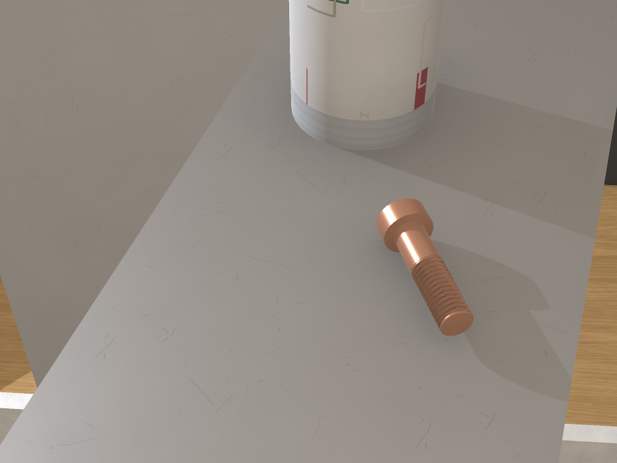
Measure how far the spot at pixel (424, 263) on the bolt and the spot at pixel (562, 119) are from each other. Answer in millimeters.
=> 119
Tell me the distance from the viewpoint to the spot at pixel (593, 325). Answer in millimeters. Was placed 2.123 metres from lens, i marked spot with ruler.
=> 2123
